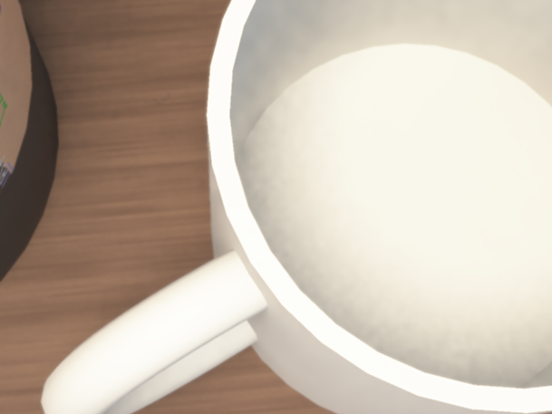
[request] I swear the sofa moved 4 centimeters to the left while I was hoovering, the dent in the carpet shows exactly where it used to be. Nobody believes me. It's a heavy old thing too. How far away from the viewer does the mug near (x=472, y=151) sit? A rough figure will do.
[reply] 26 centimeters
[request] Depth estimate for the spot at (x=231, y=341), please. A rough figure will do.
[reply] 23 centimeters
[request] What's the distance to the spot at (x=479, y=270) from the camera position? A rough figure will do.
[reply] 25 centimeters
